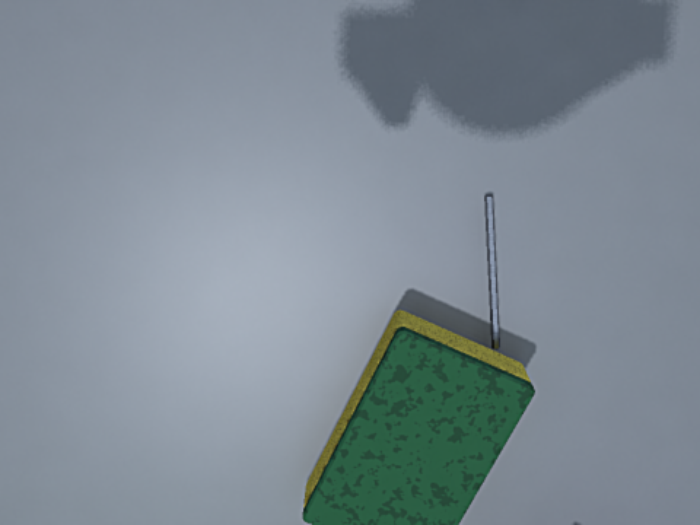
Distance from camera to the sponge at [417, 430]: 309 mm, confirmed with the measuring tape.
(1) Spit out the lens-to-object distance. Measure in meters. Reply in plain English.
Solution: 0.309 metres.
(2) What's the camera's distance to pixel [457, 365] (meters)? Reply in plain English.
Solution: It's 0.301 metres away.
